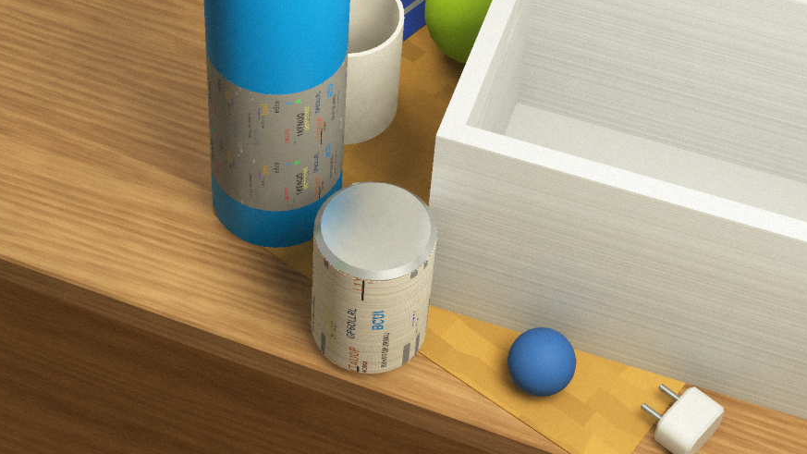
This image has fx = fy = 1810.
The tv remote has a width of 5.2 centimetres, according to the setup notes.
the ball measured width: 4.2 centimetres
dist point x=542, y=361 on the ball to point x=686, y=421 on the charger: 9.4 centimetres
